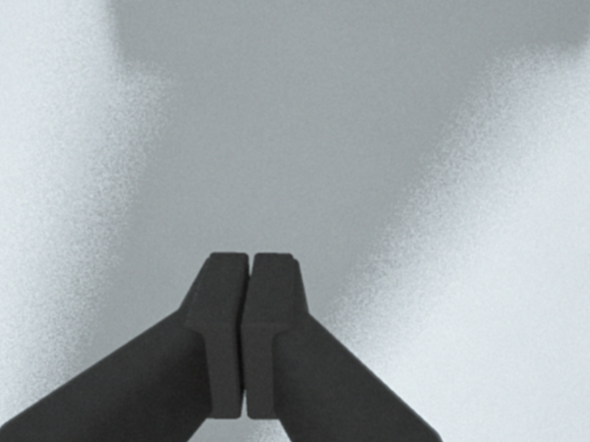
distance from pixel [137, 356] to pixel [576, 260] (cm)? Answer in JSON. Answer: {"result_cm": 16.3}
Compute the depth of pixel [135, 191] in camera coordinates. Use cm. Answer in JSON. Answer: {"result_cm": 14.3}
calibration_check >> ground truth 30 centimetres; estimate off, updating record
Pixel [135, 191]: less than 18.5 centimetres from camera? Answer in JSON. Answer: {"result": false}
